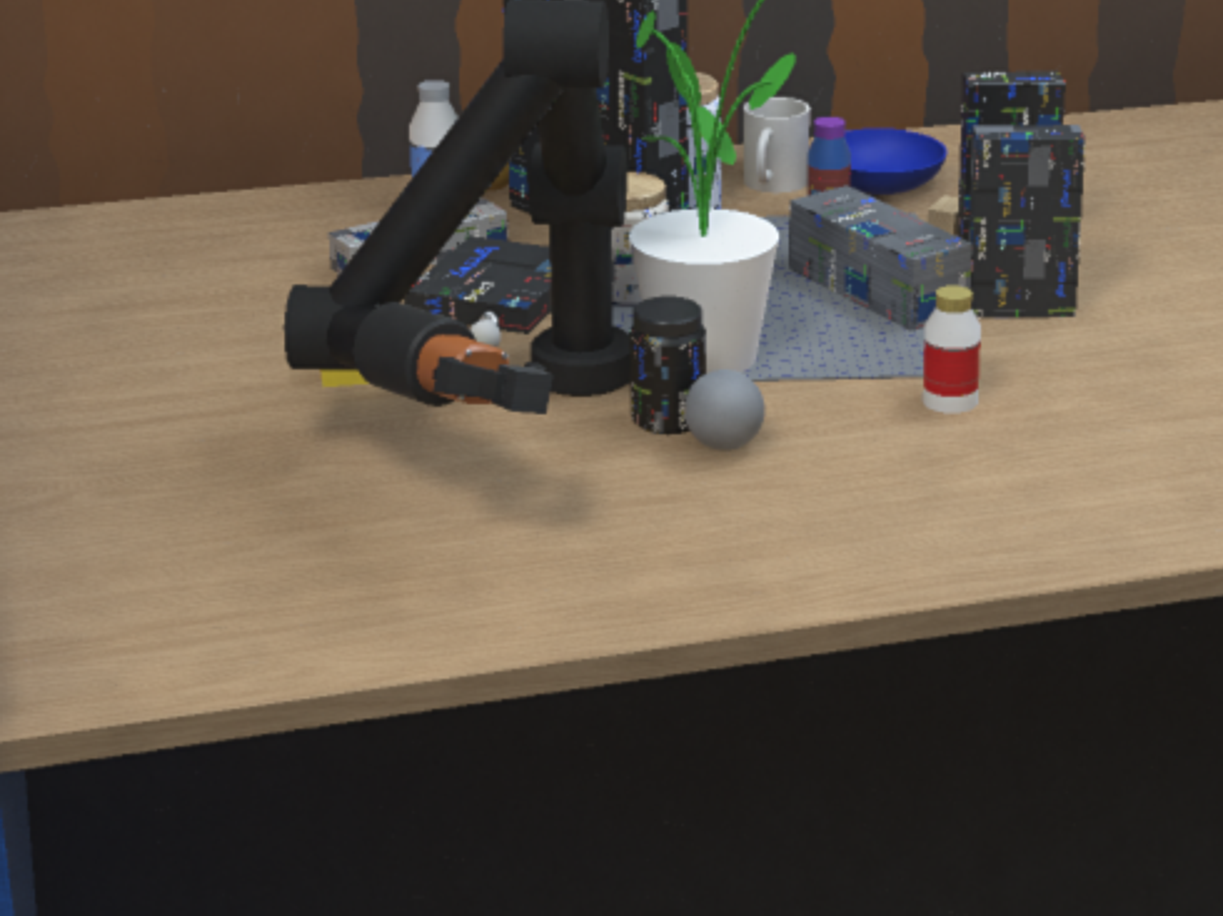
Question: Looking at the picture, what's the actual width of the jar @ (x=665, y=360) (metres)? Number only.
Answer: 0.06

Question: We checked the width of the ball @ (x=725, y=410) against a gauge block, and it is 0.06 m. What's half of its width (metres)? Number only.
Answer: 0.03

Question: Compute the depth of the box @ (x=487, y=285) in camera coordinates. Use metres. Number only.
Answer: 2.39

